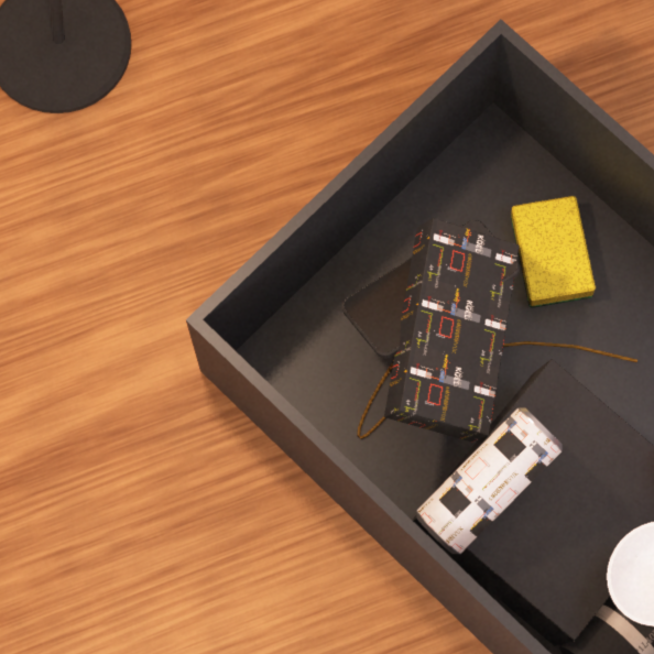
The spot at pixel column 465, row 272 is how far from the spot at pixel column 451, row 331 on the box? Roughly 6 cm.
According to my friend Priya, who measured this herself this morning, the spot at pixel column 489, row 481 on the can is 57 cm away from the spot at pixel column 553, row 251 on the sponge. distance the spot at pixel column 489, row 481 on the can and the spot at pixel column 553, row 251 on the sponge 57 cm.
